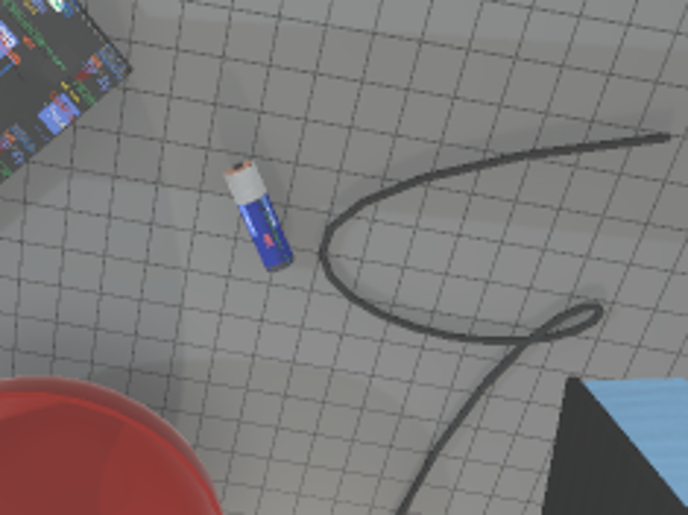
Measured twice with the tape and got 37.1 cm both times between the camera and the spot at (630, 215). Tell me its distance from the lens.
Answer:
37.1 cm
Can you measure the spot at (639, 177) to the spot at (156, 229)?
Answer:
about 21.4 cm
